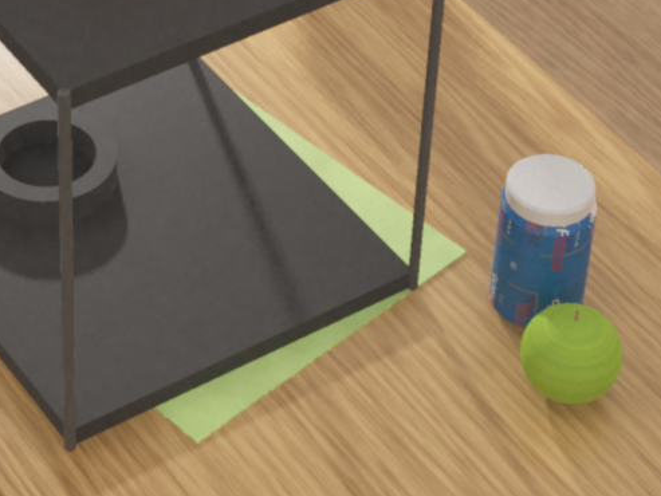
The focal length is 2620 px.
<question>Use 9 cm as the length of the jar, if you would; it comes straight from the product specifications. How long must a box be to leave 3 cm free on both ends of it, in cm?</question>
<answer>15</answer>
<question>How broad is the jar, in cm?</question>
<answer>5</answer>
